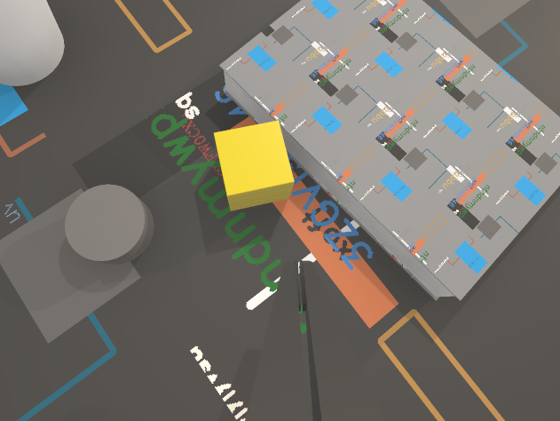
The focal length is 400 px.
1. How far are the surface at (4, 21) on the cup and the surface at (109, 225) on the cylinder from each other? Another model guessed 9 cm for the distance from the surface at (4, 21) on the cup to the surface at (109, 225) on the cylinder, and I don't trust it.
12 cm
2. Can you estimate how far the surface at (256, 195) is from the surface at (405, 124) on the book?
10 cm
